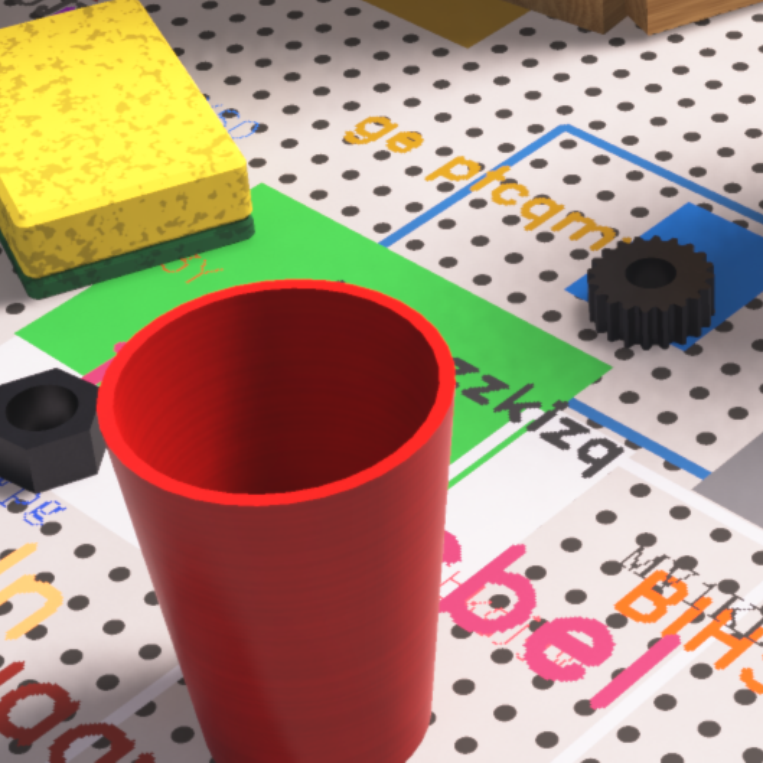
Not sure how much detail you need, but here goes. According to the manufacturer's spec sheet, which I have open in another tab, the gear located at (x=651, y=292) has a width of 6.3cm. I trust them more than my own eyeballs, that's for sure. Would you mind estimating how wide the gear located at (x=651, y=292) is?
6.3cm
